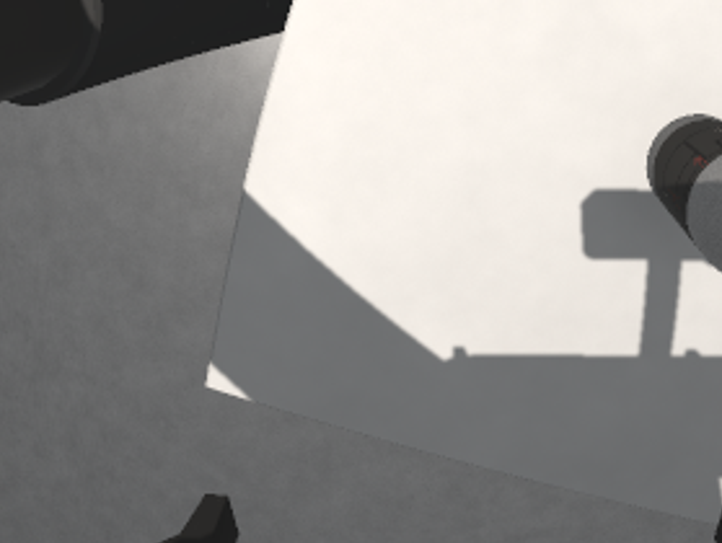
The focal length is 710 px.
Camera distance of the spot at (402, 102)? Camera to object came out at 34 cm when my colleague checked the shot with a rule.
34 cm
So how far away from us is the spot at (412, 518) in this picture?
164 cm
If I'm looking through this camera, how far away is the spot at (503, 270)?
36.5 cm
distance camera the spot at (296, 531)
170.9 cm
